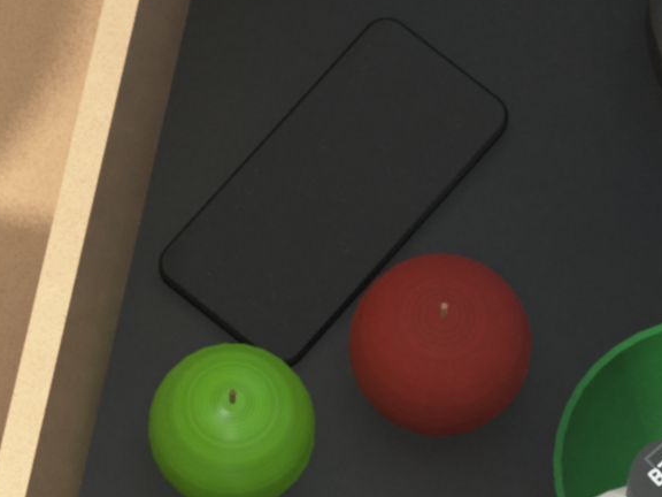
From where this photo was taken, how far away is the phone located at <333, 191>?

Roughly 261 cm.

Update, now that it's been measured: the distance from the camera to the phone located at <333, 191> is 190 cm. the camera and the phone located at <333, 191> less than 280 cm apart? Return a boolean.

true

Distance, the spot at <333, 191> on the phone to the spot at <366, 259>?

I get 2 cm.

